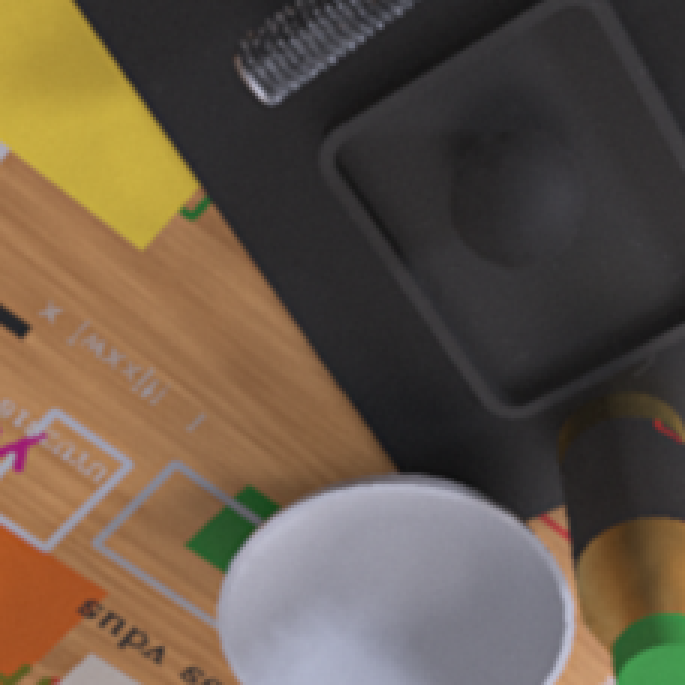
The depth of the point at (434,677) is 20.8 inches.
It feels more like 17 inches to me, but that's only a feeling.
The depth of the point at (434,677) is 20.8 inches.
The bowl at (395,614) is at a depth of 20.7 inches.
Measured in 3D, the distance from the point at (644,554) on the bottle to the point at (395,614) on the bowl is 5.6 inches.
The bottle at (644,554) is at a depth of 16 inches.
